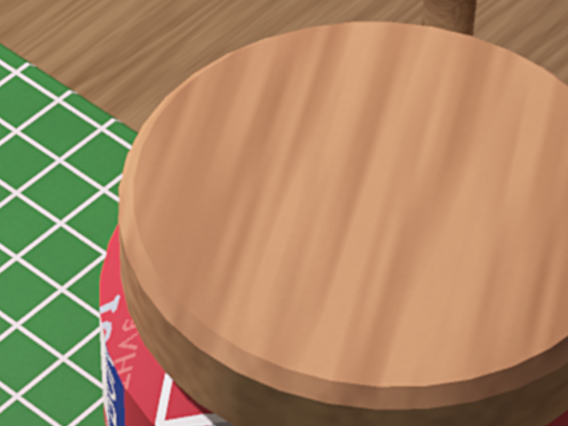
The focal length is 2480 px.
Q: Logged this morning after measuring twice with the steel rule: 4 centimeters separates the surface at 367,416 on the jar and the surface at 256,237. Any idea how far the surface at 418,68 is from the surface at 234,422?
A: 7.9 centimeters.
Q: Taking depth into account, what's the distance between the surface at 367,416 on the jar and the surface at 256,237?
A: 4 centimeters.
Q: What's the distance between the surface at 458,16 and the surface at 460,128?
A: 127.1 centimeters.
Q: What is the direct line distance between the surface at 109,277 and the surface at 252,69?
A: 4.6 centimeters.
